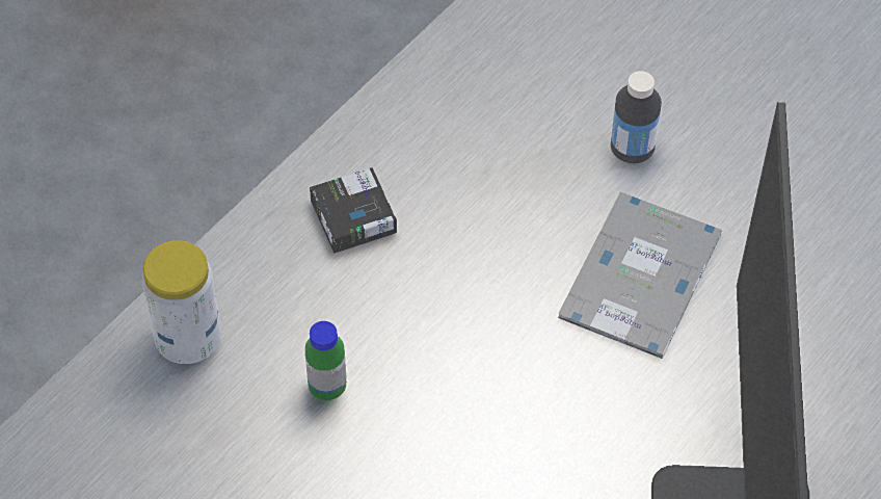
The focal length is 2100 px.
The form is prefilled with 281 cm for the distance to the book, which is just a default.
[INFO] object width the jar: 7 cm
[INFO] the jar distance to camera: 224 cm
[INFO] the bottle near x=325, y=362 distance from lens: 226 cm
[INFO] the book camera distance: 241 cm
